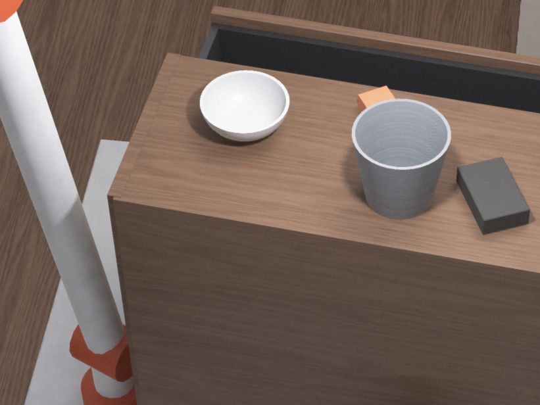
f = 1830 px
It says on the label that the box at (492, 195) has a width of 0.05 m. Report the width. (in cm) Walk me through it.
Physical size ≈ 5.0 cm (from the question)
There's nothing to calculate: the width is 5.0 cm.
